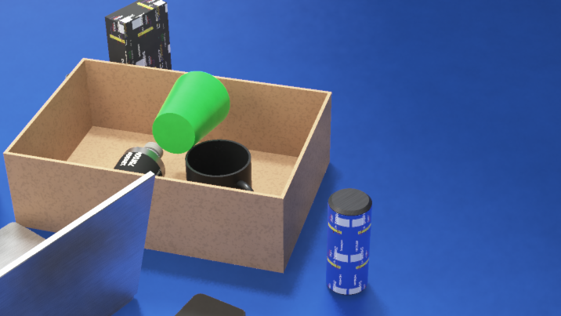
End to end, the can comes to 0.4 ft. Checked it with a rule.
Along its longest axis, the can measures 0.4 ft.
